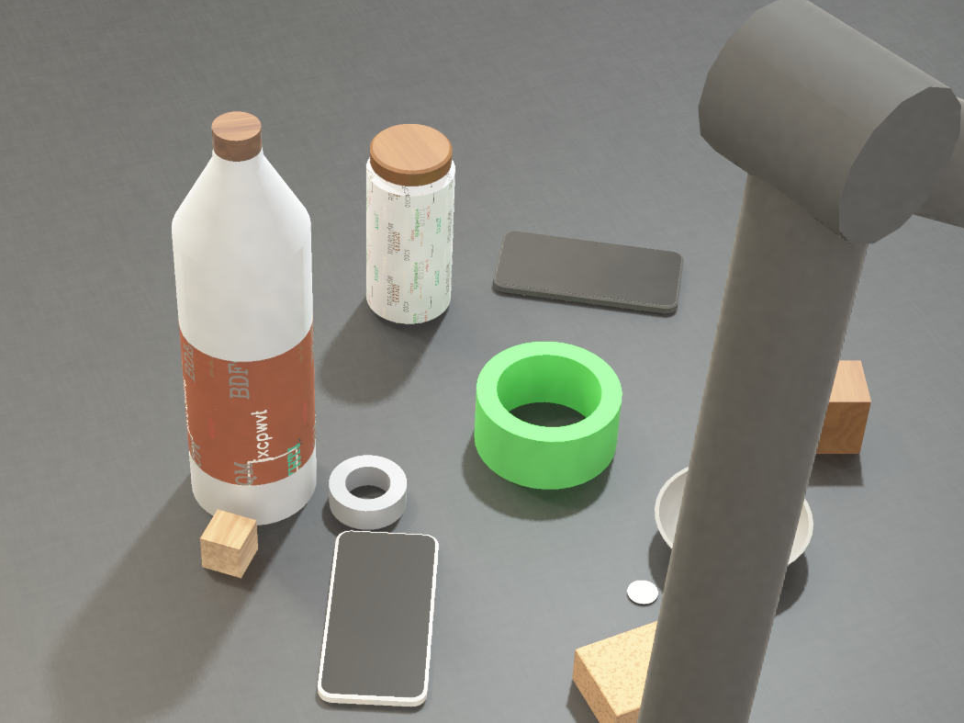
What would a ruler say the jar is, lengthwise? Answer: 16 cm
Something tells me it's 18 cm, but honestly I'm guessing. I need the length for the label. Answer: 16 cm
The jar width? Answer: 6 cm
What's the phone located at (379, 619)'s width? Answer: 7 cm
